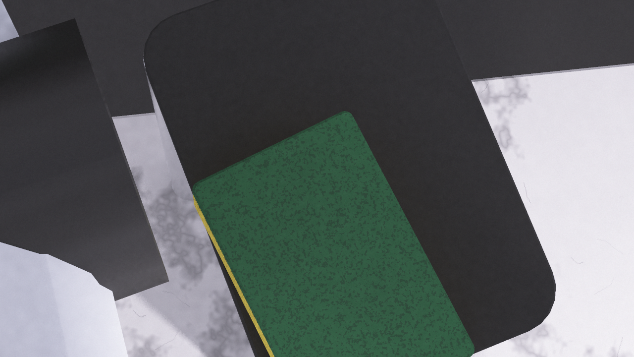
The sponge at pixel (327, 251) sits 16.2 inches from the camera.
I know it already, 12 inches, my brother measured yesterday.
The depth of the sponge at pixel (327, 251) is 12 inches.
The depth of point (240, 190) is 12 inches.
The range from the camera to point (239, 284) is 11.9 inches.
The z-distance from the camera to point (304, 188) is 12.1 inches.
